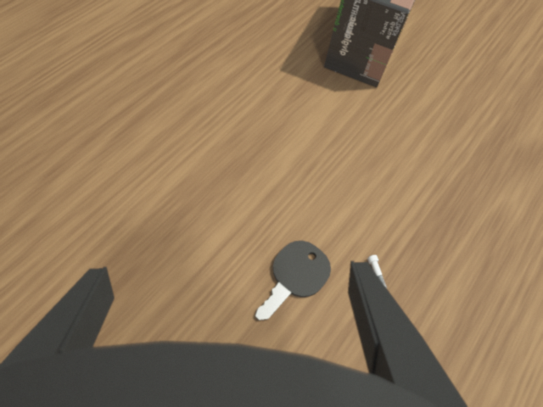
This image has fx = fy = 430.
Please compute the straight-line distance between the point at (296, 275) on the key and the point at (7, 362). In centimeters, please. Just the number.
13.4

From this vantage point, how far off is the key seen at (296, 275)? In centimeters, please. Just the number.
19.9

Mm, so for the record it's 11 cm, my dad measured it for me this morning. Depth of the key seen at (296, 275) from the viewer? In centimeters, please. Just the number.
11

